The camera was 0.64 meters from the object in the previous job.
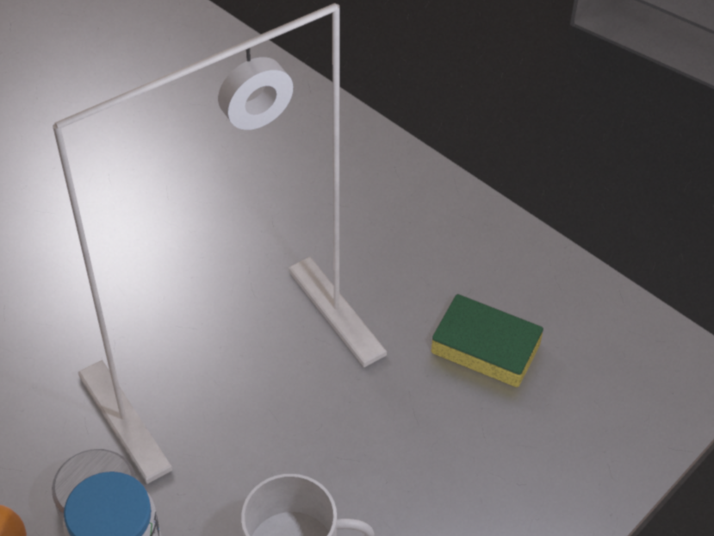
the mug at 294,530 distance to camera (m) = 1.4
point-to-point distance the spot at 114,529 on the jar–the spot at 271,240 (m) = 0.48
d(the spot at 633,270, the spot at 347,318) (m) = 1.07
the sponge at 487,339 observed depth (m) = 1.51
